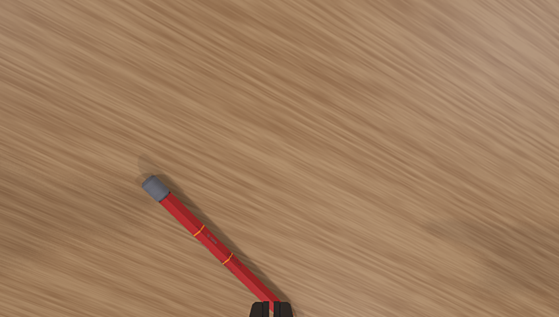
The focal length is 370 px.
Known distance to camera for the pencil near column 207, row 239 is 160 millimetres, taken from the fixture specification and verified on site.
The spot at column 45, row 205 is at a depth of 159 millimetres.
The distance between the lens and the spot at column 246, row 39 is 139 millimetres.
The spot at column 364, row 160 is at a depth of 157 millimetres.
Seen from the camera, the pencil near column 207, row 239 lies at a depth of 160 millimetres.
